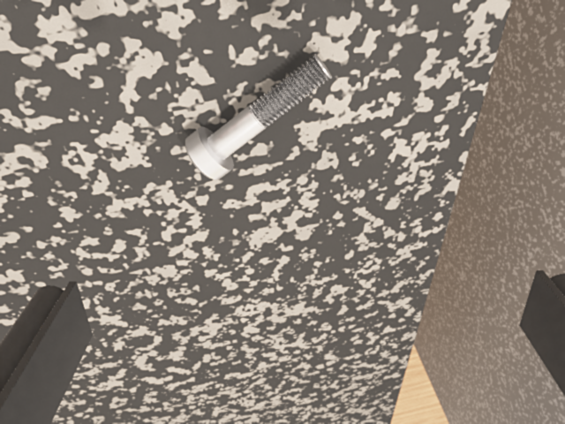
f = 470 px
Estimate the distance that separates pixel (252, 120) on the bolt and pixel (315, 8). 6.6 cm
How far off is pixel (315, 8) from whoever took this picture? 24.1 cm
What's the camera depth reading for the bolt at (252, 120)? 25.6 cm
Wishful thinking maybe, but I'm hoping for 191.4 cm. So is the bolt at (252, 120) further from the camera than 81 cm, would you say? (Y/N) N
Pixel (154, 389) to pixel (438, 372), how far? 63.9 cm
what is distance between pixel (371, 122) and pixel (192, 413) 43.4 cm
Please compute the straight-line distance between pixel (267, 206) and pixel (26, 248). 16.8 cm
